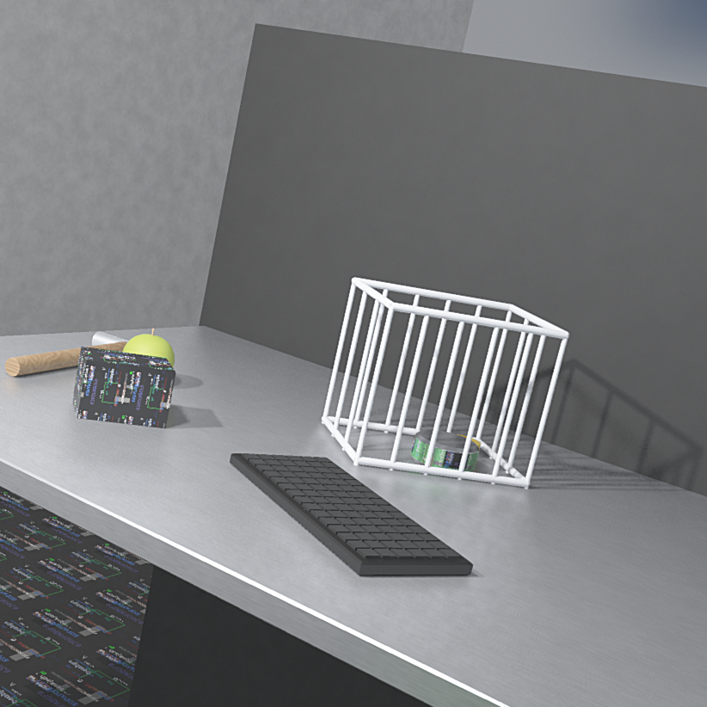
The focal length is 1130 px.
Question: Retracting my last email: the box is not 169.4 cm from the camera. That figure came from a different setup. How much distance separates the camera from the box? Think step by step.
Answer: Physical size ~ 11.7 cm
Endpoints: (75, 381), (171, 394)
Size in the image = sqrt((171 - 75)**2 + (394 - 381)**2) = 97 px
Depth = focal length * physical size / size in the image = 1130 * 11.7 / 97 = 136.3 cm
